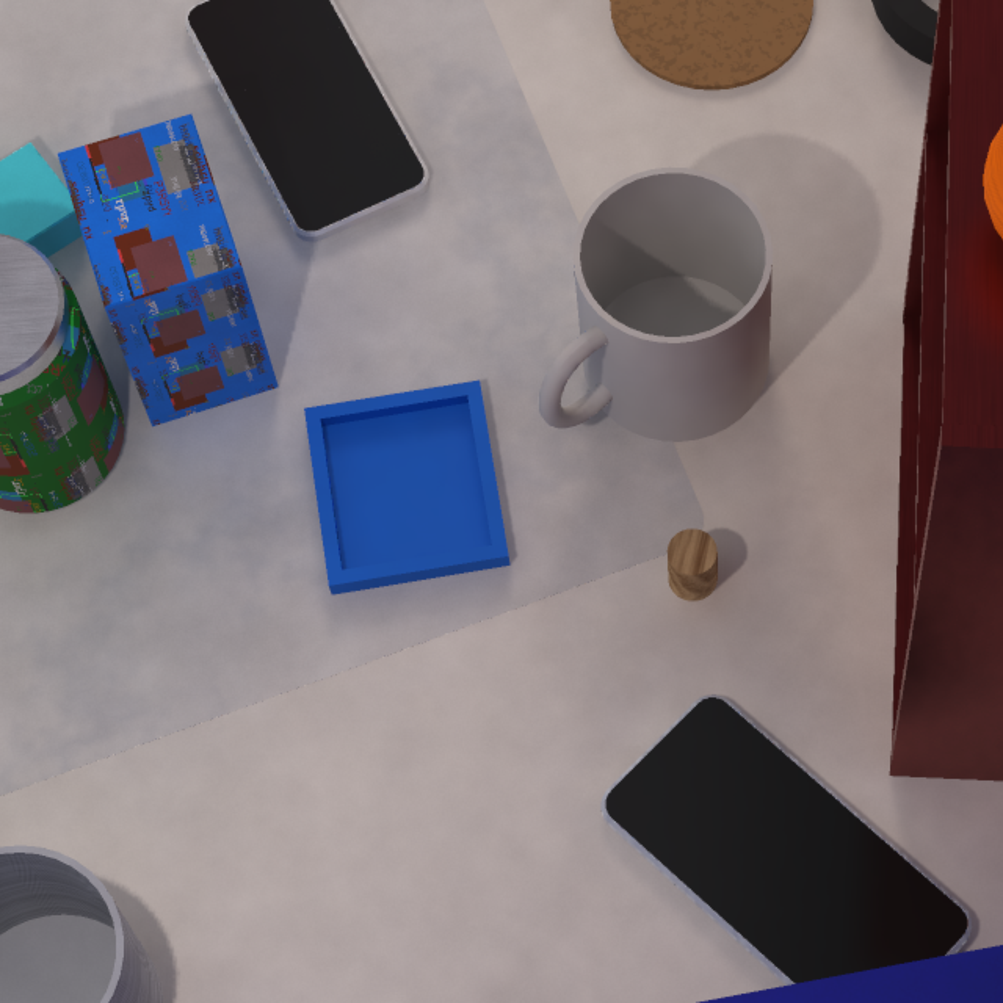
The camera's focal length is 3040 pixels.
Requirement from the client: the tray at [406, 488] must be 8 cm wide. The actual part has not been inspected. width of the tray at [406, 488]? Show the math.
Depth ≈ 138.6 cm
Edge pixels: (316, 501), (494, 472)
Apparent size = √((494 - 316)² + (501 - 472)²) = 180 px
Real size = depth × apparent size / focal length = 138.6 × 180 / 3040 = 8.2 cm
